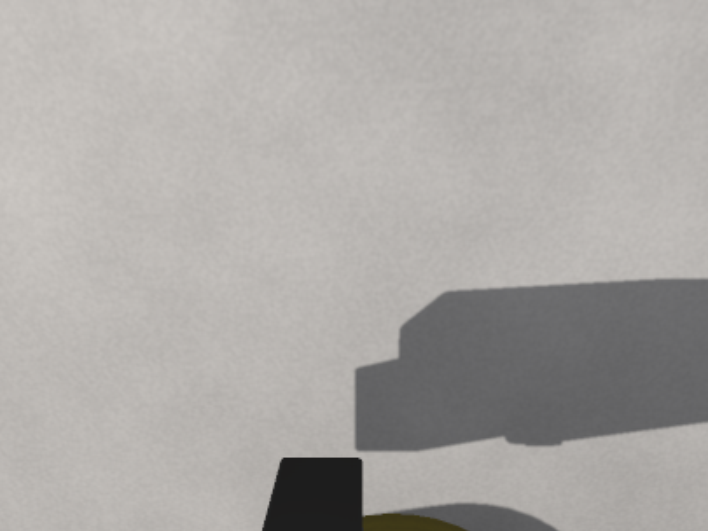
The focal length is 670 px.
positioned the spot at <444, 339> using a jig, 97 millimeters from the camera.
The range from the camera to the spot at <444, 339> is 97 millimeters.
